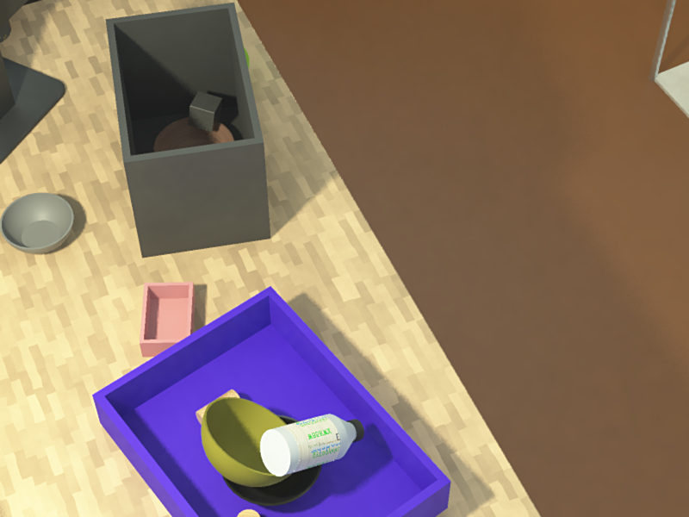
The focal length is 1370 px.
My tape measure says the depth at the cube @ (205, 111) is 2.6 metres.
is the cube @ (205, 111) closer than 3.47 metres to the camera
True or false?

true

